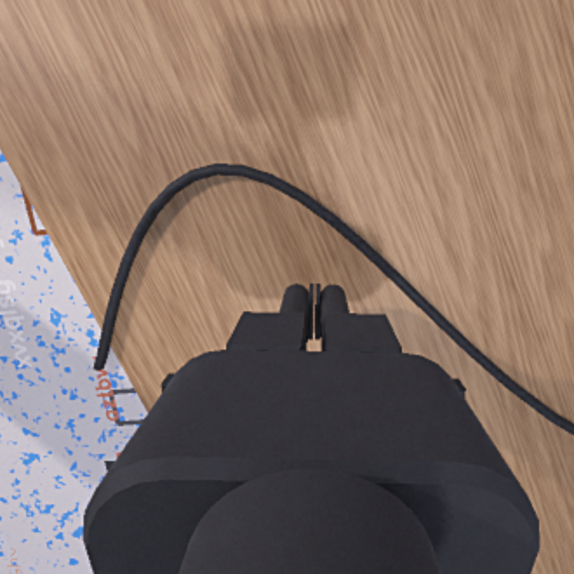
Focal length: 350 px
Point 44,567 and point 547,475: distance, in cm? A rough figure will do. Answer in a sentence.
Point 44,567 and point 547,475 are 33 centimeters apart.

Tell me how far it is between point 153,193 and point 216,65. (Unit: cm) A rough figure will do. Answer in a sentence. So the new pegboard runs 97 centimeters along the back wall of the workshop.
Measured point to point, point 153,193 and point 216,65 are 7 centimeters apart.

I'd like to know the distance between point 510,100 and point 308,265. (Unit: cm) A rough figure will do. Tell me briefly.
Straight-line distance, point 510,100 to point 308,265: 13 centimeters.

